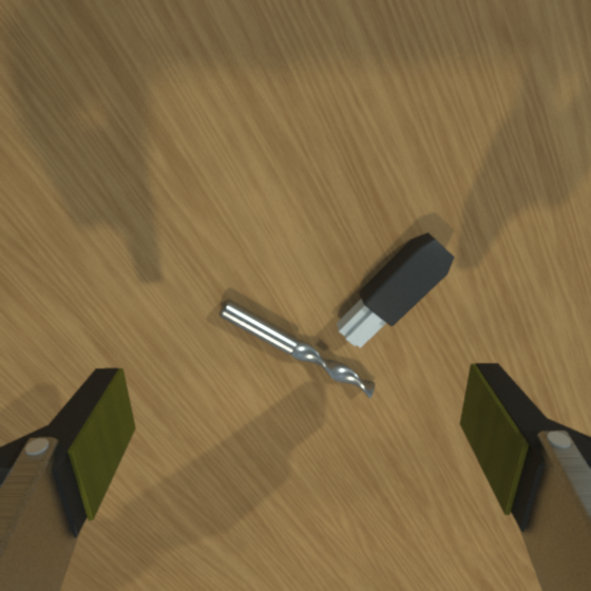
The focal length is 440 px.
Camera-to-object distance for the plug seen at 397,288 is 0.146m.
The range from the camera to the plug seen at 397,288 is 0.146m.
